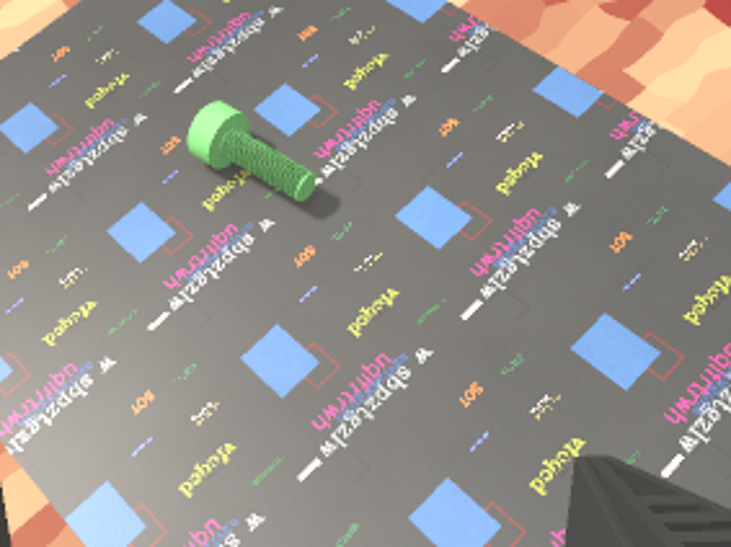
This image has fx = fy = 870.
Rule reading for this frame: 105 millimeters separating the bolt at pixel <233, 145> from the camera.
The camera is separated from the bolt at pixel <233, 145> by 105 millimeters.
